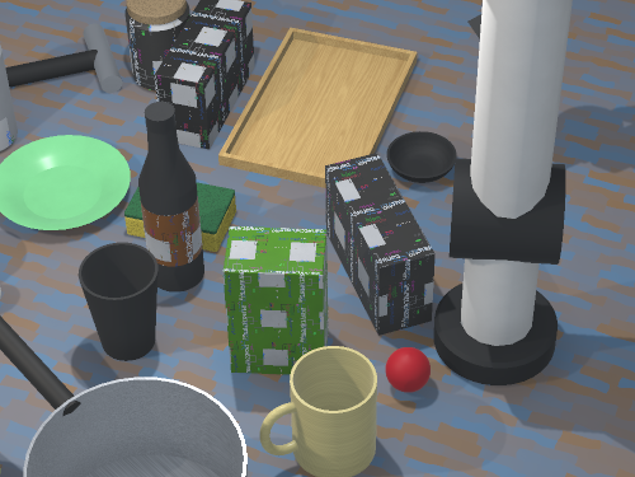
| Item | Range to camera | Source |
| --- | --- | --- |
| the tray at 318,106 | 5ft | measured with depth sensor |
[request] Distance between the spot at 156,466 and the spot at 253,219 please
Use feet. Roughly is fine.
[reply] 1
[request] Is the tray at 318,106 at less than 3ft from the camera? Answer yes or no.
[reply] No.
